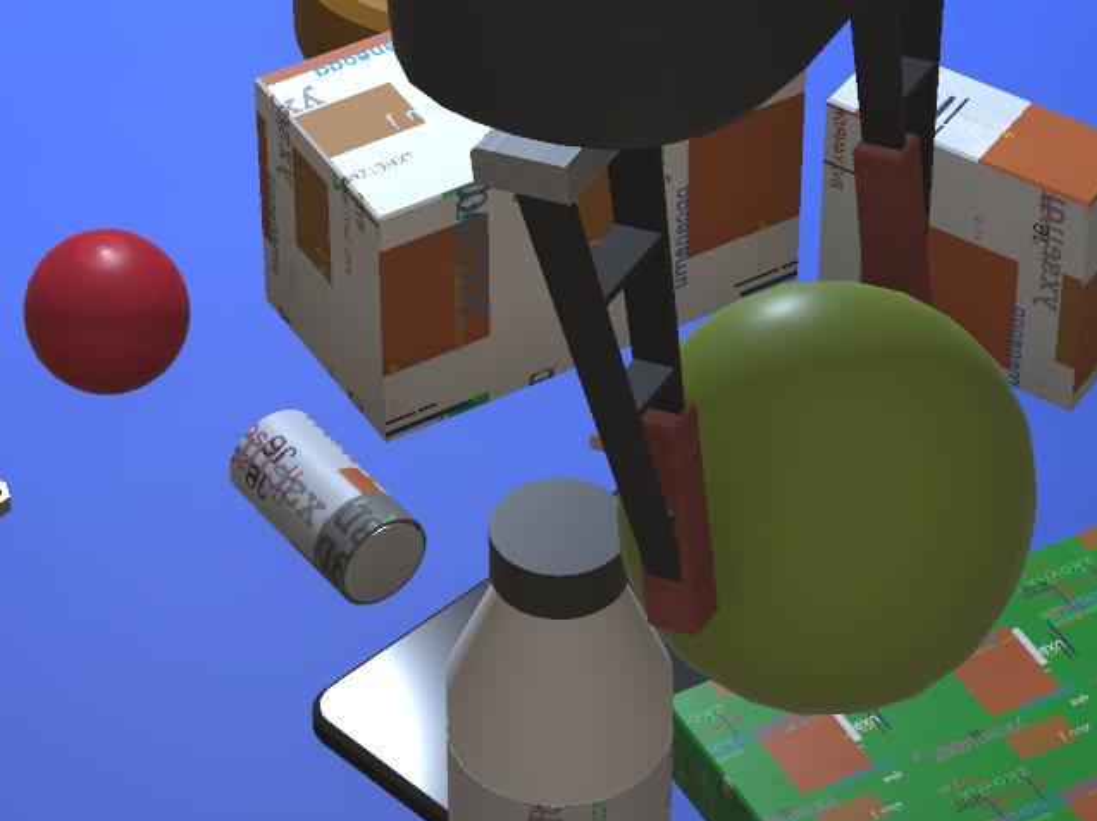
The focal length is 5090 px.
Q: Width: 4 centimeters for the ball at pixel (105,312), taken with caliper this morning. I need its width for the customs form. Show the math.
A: Actual span = 4.0 cm (your figure)
There's nothing to calculate: the width is 4.0 cm.
